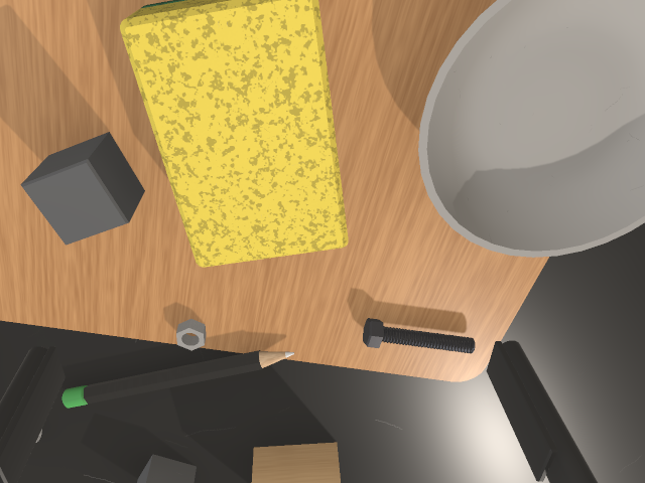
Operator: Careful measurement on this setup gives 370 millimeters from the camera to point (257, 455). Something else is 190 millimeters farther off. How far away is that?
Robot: Going by the figure you gave, it's 560 millimeters.
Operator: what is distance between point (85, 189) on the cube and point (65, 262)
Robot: 79 millimeters
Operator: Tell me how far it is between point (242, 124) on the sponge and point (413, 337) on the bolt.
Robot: I get 170 millimeters.
